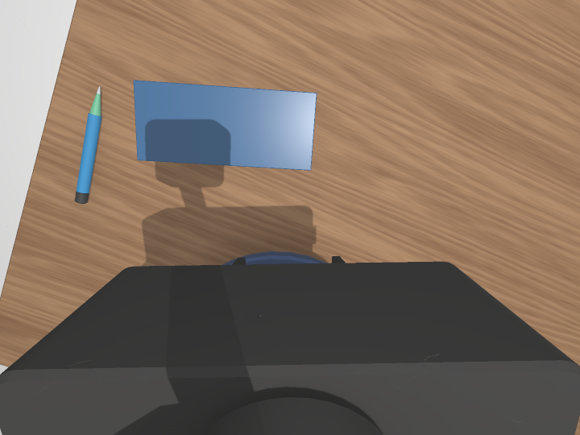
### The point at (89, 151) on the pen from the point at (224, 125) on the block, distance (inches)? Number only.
5.7

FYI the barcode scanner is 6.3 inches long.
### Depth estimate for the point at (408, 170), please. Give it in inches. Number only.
12.1

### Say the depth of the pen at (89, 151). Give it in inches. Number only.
11.3

